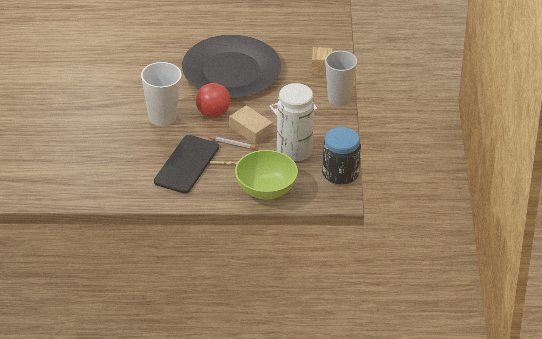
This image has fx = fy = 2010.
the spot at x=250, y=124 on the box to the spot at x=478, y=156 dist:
2.7 feet
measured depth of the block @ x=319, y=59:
13.9 feet
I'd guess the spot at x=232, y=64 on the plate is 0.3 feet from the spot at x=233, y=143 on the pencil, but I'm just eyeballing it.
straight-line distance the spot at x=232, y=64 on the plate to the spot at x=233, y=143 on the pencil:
0.8 feet
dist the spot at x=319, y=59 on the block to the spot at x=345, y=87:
0.4 feet
